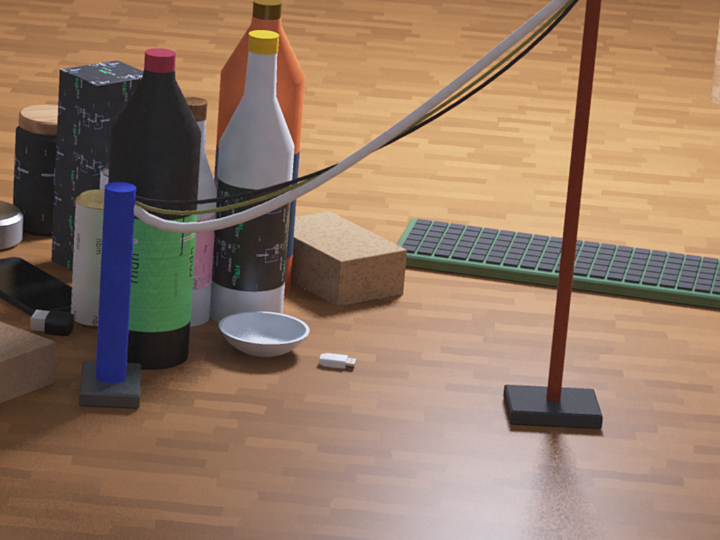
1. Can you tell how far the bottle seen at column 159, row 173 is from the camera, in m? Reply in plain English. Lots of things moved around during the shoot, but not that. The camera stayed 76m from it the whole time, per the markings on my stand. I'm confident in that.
Roughly 2.99m. The 76m figure must have the wrong number or unit.
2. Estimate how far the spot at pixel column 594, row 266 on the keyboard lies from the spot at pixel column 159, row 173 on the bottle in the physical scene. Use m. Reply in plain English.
Close to 0.61m.
